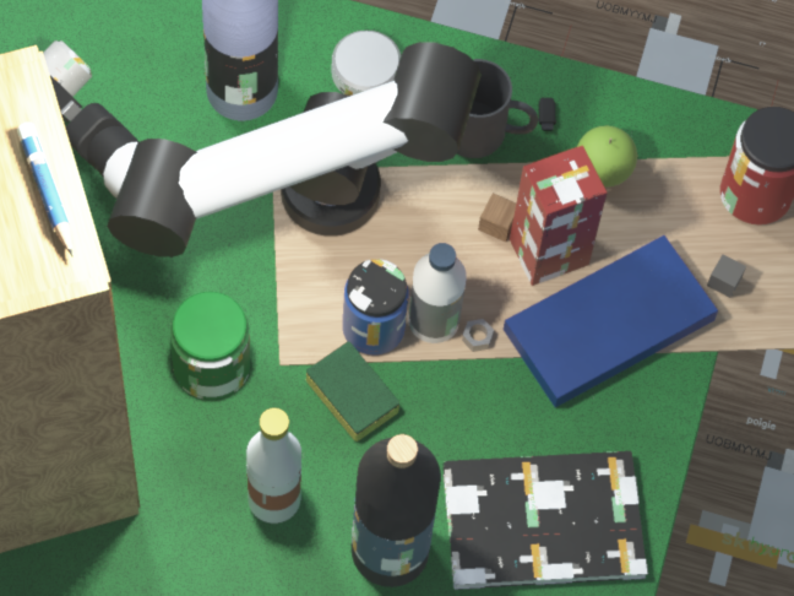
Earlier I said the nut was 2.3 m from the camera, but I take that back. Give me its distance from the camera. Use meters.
3.03
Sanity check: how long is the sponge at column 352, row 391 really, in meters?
0.1
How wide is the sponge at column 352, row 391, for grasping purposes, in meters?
0.07
